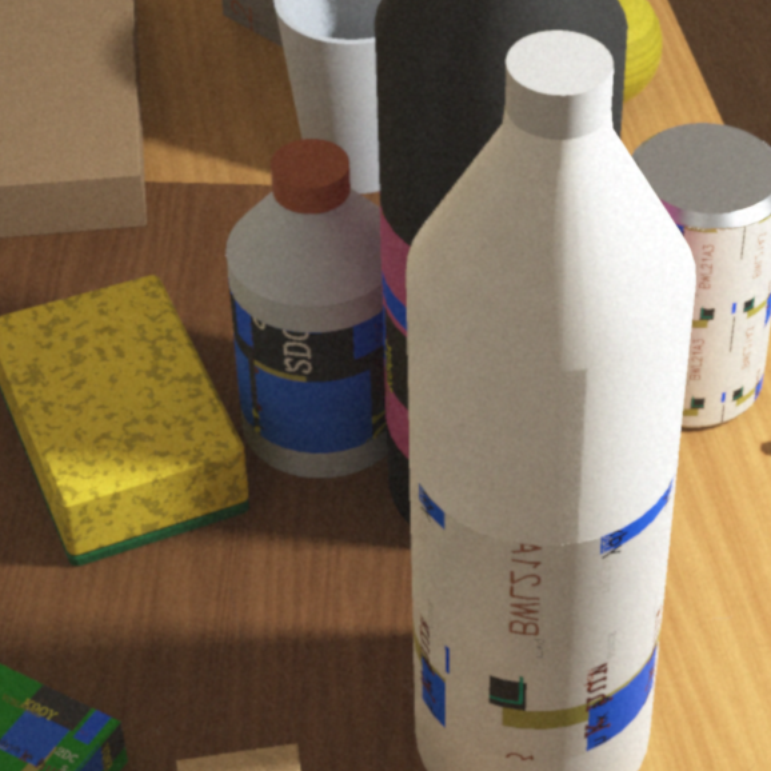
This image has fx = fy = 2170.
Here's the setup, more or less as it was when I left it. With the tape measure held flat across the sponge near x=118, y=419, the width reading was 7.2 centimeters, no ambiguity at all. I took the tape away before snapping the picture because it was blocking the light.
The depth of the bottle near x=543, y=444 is 60.7 centimeters.
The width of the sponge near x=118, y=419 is 7.2 centimeters.
